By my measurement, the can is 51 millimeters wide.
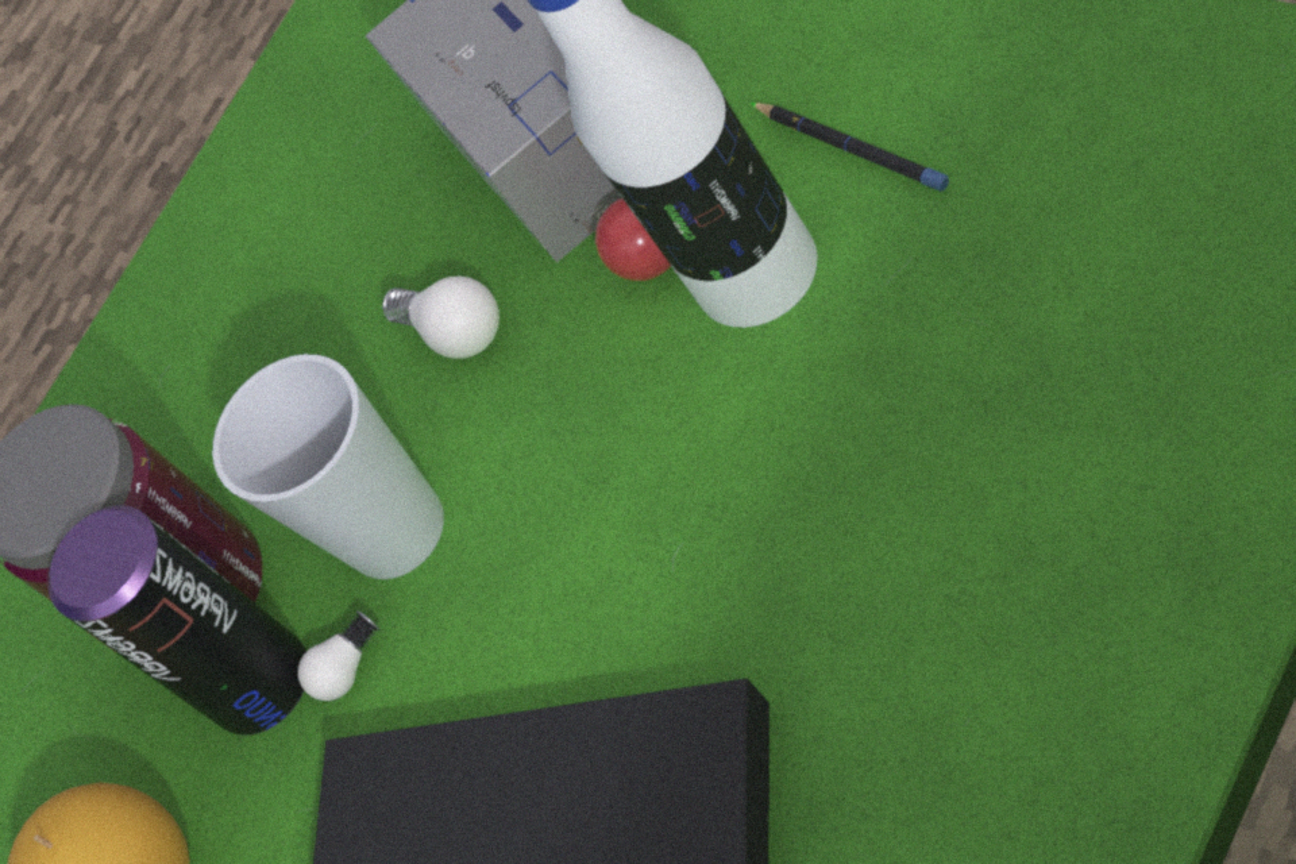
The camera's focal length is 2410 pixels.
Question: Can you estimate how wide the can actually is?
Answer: 51 millimeters wide.

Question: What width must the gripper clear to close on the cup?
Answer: 63 millimeters

